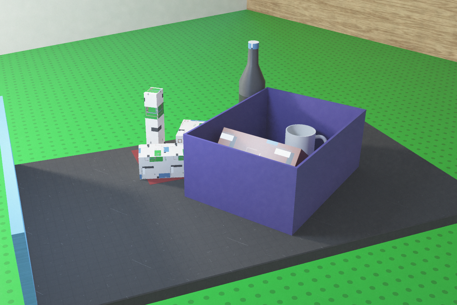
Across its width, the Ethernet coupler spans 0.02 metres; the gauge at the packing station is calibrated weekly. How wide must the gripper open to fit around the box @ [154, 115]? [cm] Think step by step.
Depth ≈ 151.4 cm
Opposite edges: (145, 115), (163, 115)
Size in the image = 163 − 145 = 18 px
Focal length ≈ 560 px
Physical size = depth × size in the image ÷ focal length = 151.4 × 18 ÷ 560 = 4.9 cm
